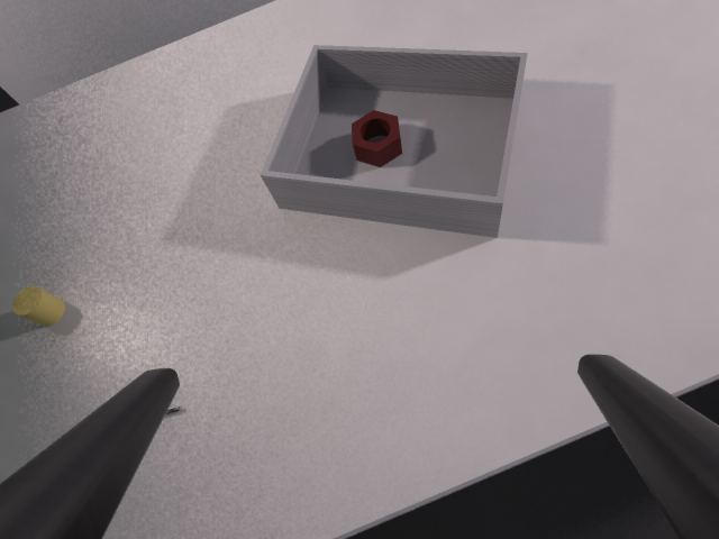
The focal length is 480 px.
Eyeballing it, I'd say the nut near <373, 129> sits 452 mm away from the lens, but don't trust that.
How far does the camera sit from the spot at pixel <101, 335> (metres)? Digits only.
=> 0.375
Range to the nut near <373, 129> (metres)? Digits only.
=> 0.405
